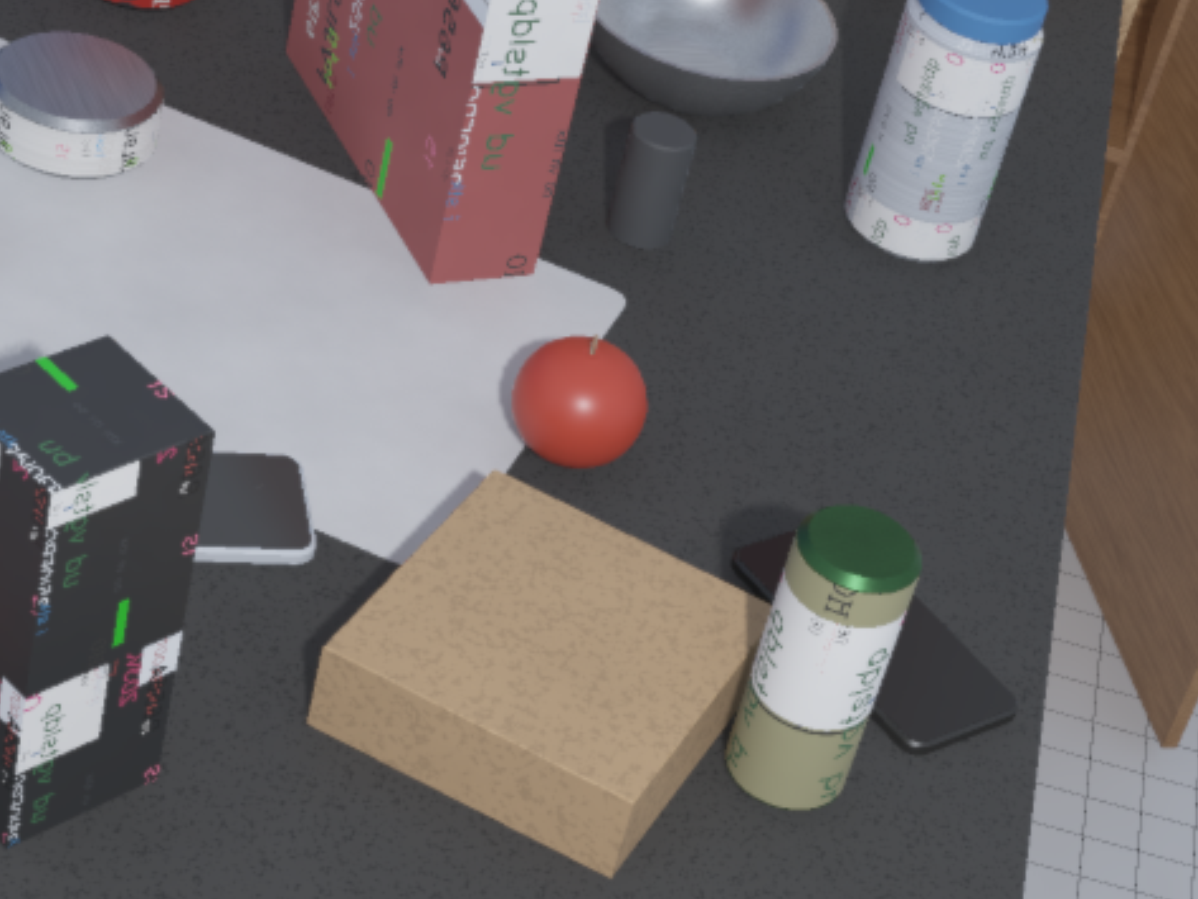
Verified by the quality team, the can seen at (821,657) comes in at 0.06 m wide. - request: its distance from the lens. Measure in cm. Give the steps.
Physical span ≈ 6.0 cm (your figure)
Opposite edges: (764, 638), (881, 677)
Apparent span = √((881 − 764)² + (677 − 638)²) = 123 px
Focal length ≈ 3180 px
Depth = focal length × physical span / apparent span = 3180 × 6.0 / 123 = 155.1 cm
